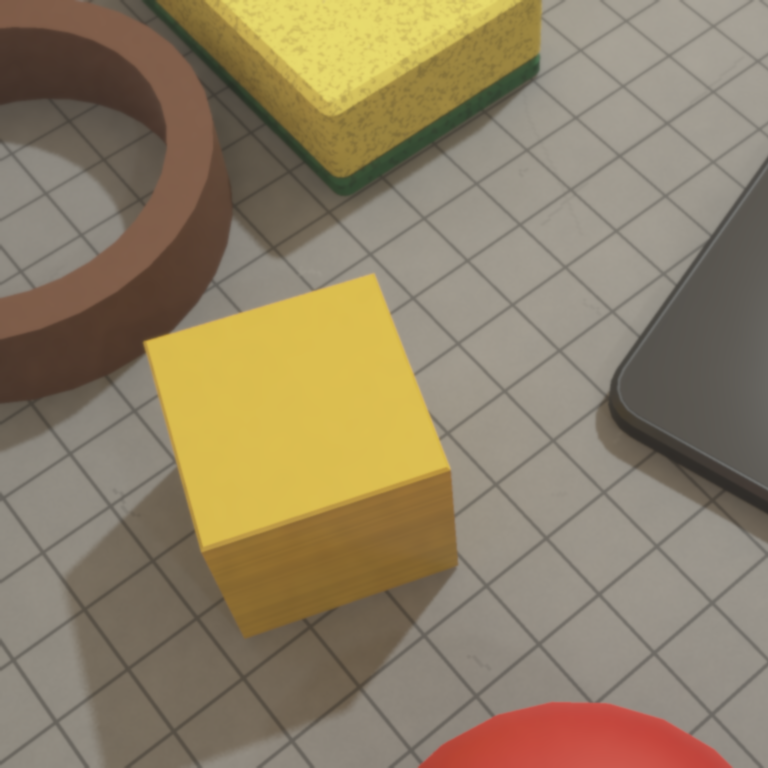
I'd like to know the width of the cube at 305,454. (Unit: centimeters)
4.3 cm

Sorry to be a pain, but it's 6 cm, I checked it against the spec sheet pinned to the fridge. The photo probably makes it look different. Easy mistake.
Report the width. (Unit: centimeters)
6 cm

